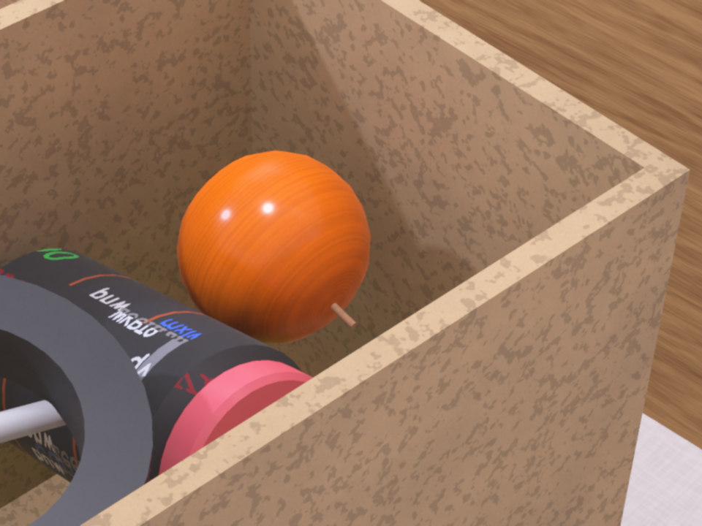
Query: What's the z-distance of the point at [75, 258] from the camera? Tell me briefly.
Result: Its depth is about 63.3 cm.
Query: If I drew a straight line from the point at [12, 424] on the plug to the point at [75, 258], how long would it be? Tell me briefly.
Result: Looks like 11.2 cm.
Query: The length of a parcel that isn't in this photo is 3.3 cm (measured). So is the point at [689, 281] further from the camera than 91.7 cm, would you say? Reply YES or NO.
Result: YES
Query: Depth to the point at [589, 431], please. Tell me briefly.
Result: I'd estimate 59 cm.
